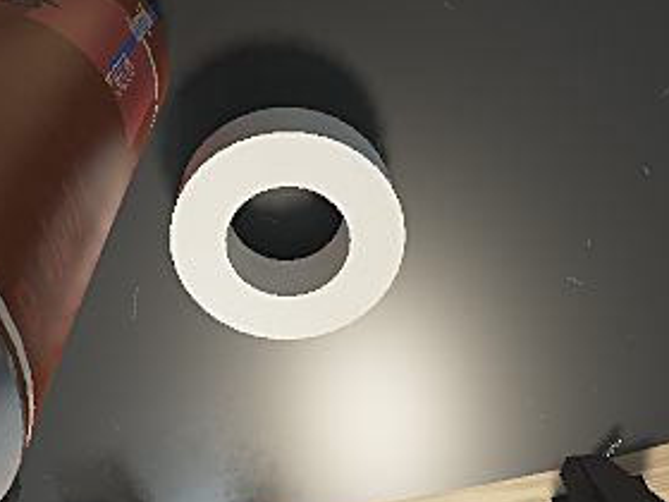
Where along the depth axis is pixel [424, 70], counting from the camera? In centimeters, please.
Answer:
18.5 cm, roughly.
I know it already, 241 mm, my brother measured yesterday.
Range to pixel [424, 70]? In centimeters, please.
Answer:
The camera is 24.1 cm from pixel [424, 70].
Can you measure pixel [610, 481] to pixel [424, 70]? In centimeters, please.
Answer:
14.8 cm
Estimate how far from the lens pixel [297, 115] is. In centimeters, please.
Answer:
23.6 cm from the camera.
